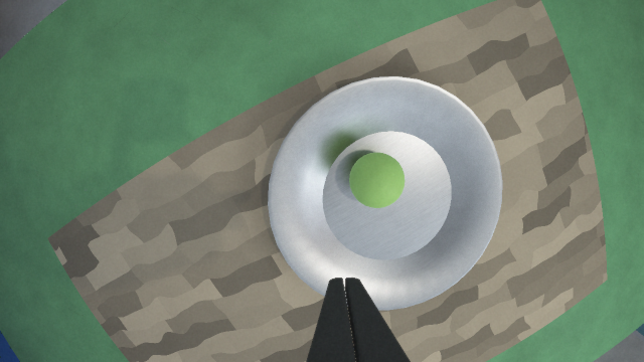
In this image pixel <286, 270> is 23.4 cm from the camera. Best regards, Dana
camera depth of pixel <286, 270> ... 23.4 cm
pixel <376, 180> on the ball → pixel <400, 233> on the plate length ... 6.2 cm
